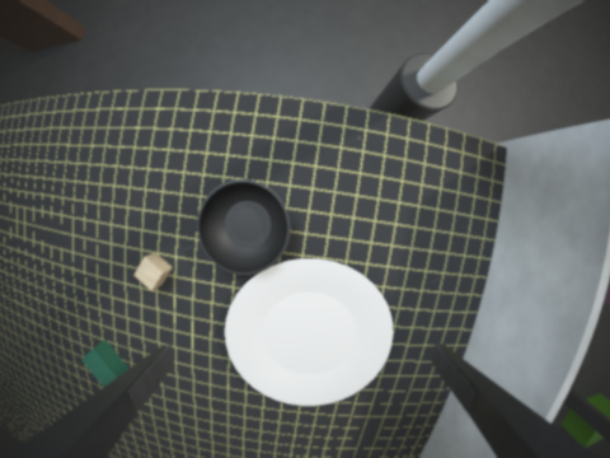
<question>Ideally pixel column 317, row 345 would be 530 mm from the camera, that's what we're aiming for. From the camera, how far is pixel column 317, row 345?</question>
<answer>approximately 418 mm</answer>
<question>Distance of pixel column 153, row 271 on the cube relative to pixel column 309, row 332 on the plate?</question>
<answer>approximately 240 mm</answer>
